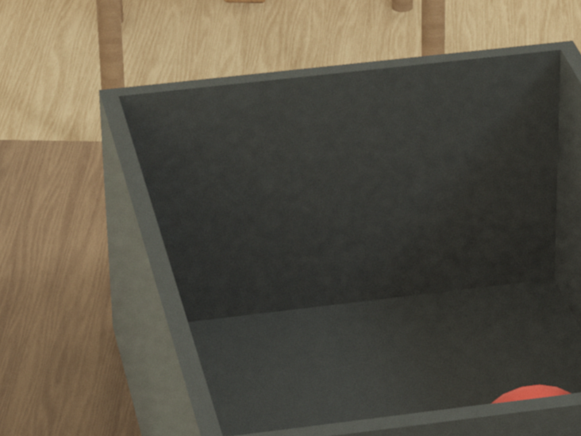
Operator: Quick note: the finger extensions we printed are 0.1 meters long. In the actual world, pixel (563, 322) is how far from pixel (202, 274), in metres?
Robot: Approximately 0.23 meters.
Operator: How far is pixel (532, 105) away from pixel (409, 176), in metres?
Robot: Approximately 0.09 meters.
